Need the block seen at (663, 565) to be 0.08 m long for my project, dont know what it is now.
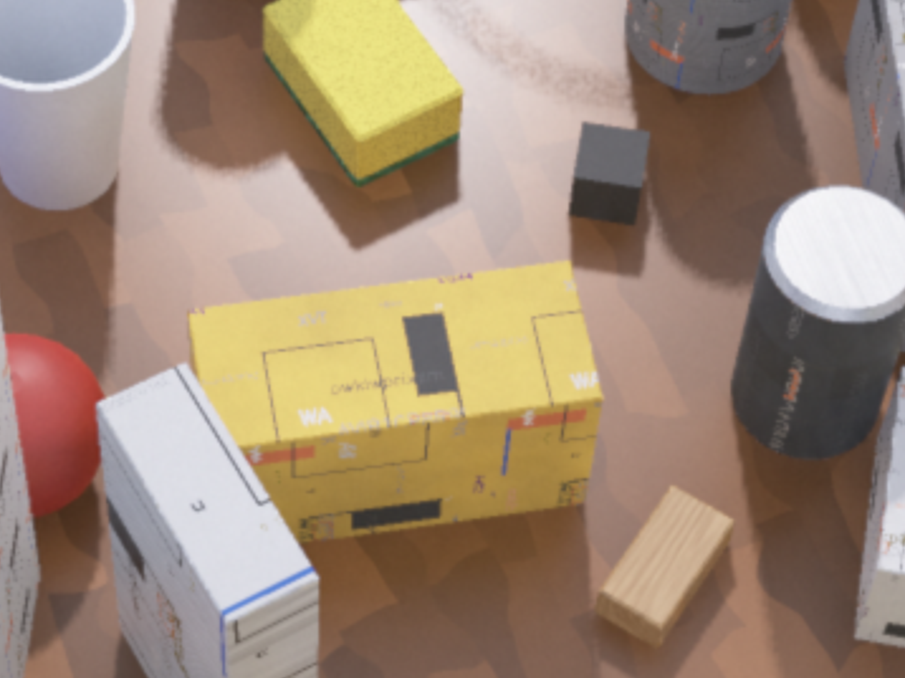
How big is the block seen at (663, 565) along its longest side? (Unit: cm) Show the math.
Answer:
Depth ≈ 127.3 cm
Endpoints: (624, 625), (704, 505)
Size in pixels = √((704 - 624)² + (625 - 505)²) = 144 px
Focal length ≈ 3050 px
Physical size = depth · size in pixels / focal length = 127.3 · 144 / 3050 = 6.0 cm
